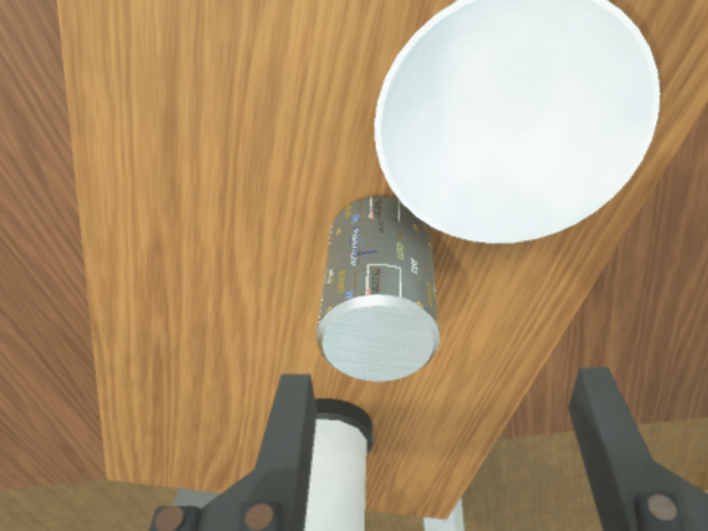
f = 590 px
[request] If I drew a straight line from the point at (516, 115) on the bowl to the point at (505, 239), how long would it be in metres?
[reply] Roughly 0.079 m.
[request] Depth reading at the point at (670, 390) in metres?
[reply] The point at (670, 390) sits about 0.536 m away.
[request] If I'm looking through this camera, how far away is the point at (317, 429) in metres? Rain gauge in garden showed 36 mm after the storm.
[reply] Roughly 0.54 m.
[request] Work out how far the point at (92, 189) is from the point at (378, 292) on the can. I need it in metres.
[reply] They're about 0.225 m apart.
